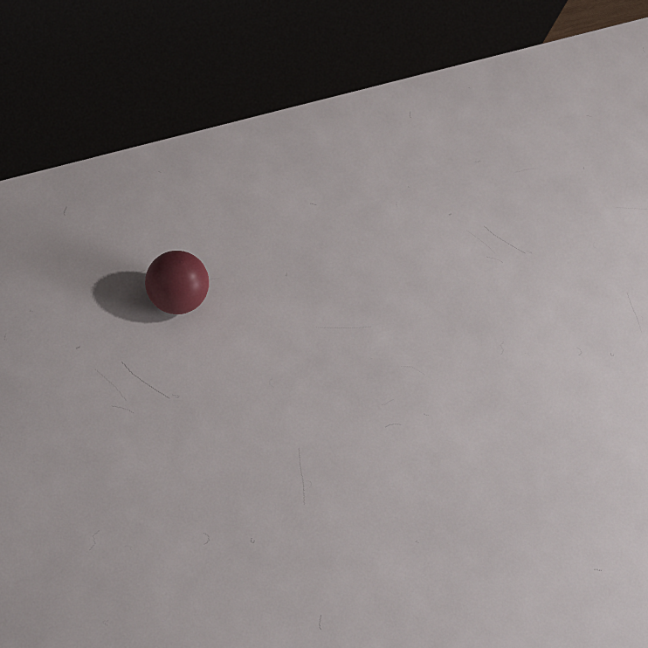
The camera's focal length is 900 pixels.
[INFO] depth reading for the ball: 438mm
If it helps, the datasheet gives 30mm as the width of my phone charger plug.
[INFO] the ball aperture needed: 31mm
